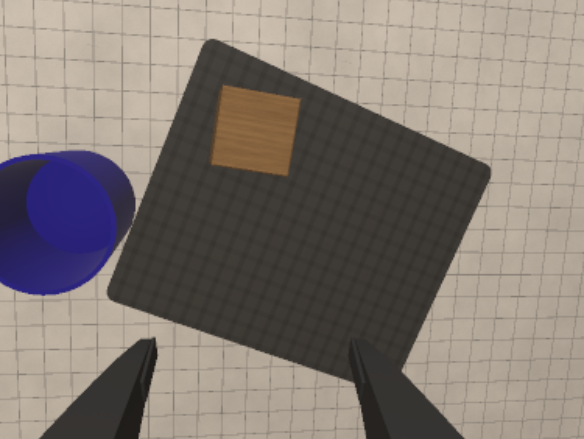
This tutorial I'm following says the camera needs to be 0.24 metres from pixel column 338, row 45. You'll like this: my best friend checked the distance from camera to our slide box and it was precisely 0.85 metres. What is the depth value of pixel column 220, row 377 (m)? about 0.41 metres
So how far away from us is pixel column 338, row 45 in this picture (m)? about 0.38 metres
